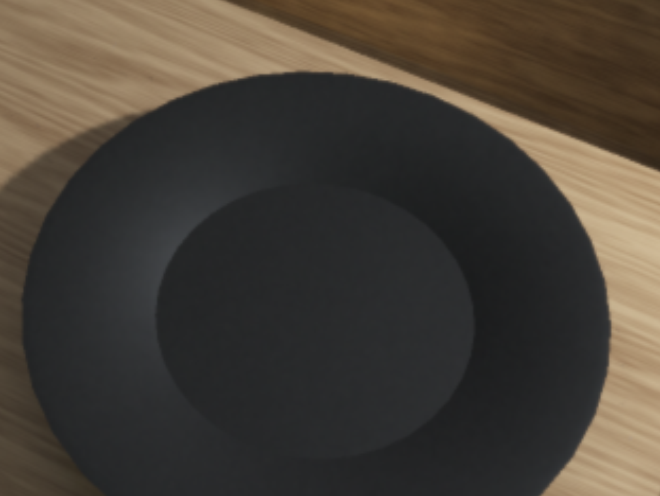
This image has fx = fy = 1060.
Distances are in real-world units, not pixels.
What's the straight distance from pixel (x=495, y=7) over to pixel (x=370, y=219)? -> about 9.5 in
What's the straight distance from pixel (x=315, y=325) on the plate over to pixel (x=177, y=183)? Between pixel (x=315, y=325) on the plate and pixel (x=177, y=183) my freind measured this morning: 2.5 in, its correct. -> 2.5 in
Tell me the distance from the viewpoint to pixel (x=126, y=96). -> about 14.2 in
